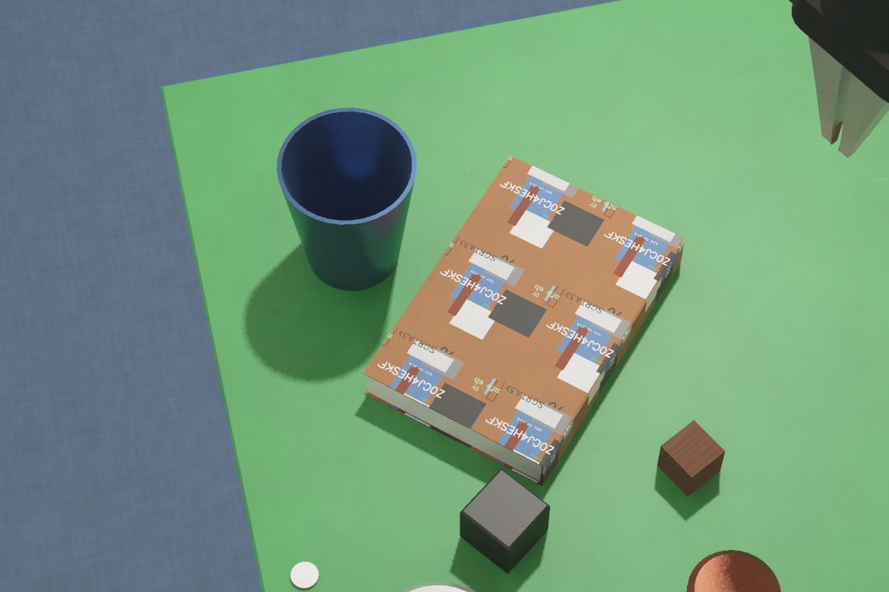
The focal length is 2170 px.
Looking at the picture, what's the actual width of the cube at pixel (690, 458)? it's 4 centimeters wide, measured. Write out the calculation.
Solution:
Real span ≈ 4.0 cm (from the question)
No estimate is needed, so the answer is 4.0 cm.
